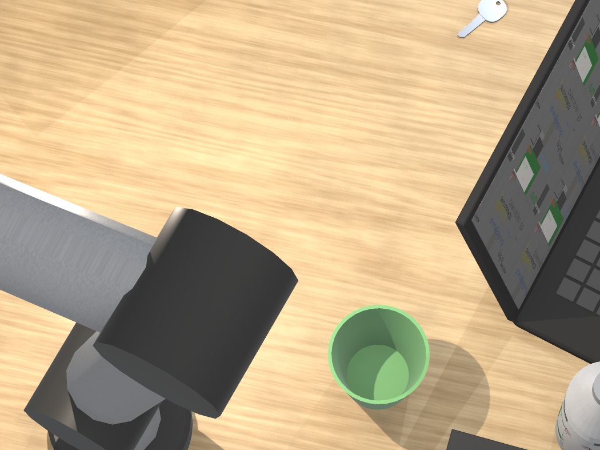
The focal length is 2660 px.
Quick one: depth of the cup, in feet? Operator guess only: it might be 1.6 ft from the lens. 7.4 ft.
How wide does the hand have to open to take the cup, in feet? 0.3 ft.
